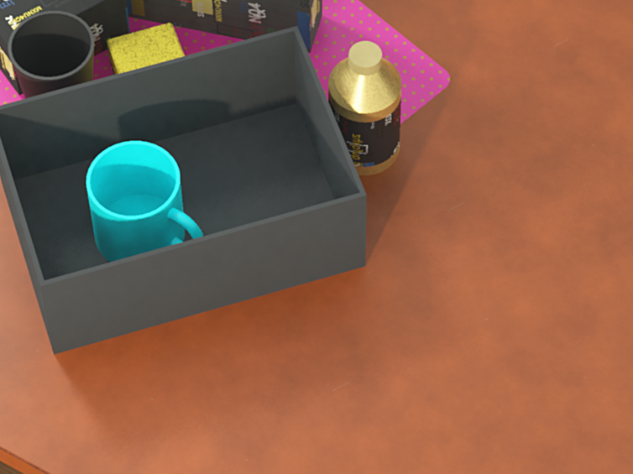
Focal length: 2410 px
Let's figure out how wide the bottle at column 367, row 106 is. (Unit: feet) 0.2ft
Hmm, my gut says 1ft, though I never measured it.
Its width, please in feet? 0.2ft
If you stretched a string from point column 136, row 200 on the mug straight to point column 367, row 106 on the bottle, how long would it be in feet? 0.8ft
